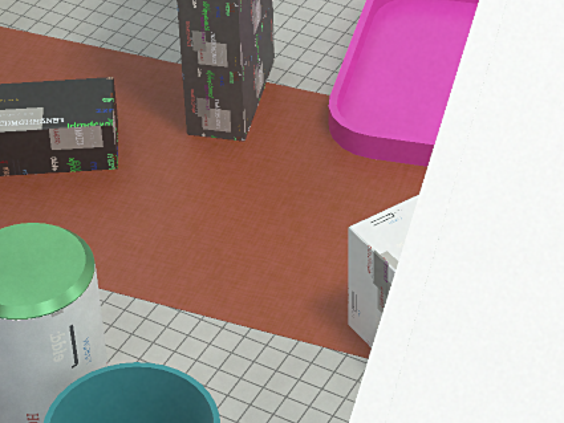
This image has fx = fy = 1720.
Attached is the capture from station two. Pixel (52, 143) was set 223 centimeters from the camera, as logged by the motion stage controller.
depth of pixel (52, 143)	223 centimeters
